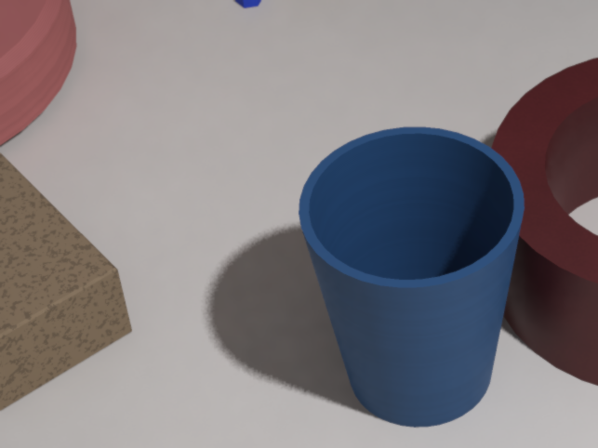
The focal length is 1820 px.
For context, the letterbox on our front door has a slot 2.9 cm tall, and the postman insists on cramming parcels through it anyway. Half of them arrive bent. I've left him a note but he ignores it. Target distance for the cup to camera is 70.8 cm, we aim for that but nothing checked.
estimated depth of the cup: 57.3 cm
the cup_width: 6 cm
